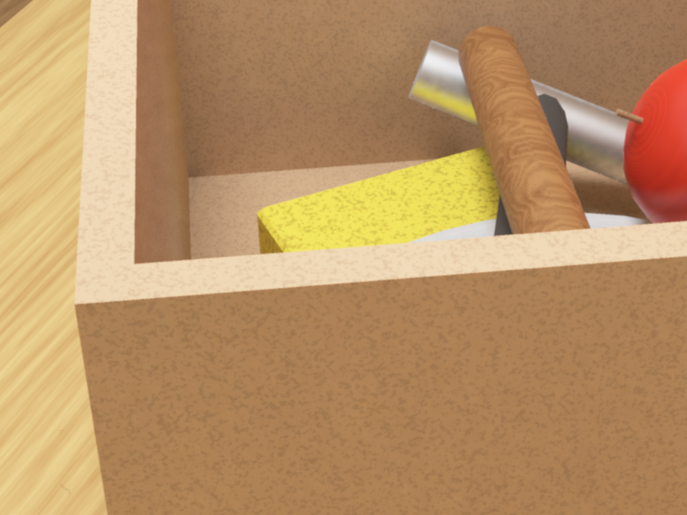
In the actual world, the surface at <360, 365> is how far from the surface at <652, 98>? 27cm
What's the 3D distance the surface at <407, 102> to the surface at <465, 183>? 7cm
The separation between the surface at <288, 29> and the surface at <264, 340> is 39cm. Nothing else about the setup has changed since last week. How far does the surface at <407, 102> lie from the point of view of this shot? 79cm
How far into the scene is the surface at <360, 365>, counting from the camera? 40cm
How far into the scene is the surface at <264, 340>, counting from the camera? 39cm
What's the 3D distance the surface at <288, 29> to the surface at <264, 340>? 39cm
